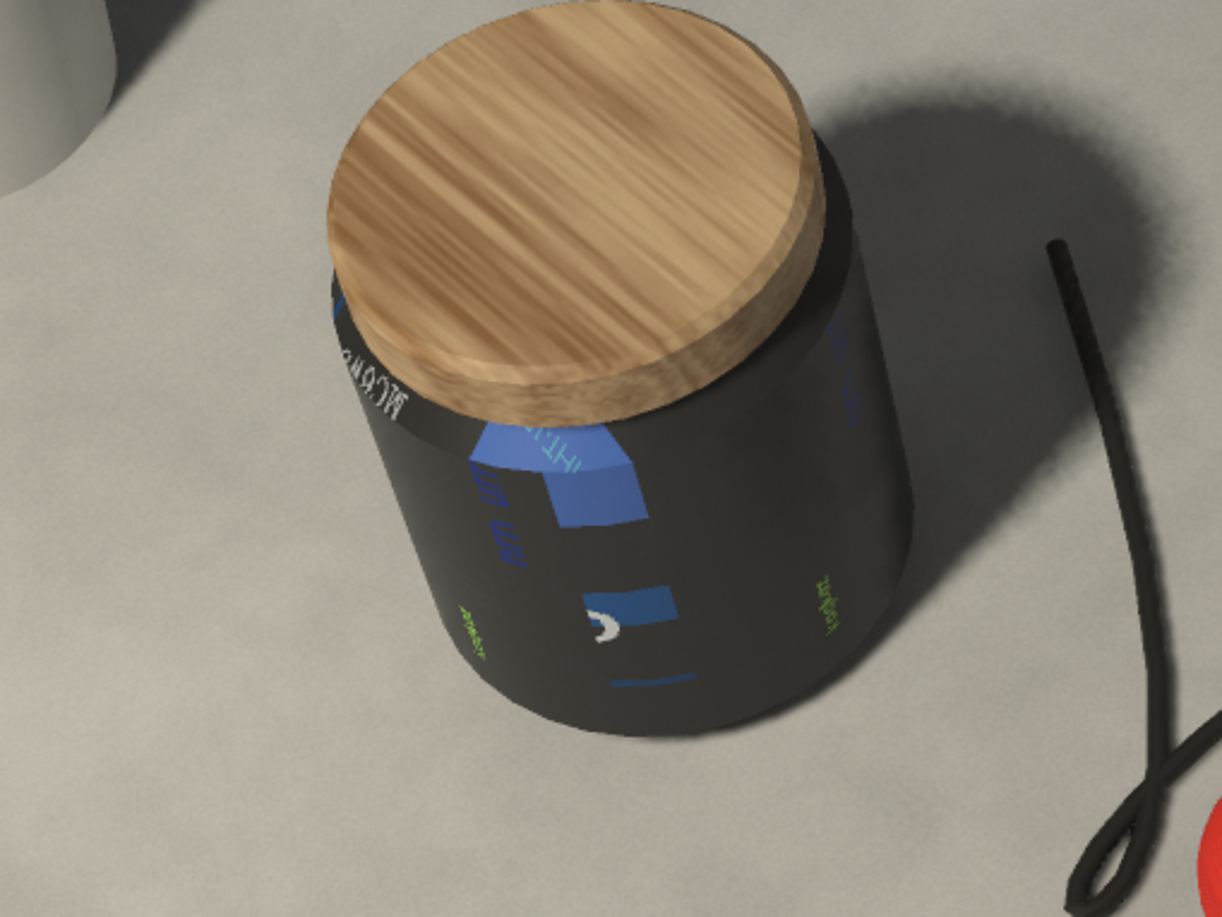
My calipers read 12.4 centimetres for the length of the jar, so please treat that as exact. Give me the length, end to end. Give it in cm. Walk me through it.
True size = 12.4 cm (from the question)
There's nothing to calculate: the length is 12.4 cm.
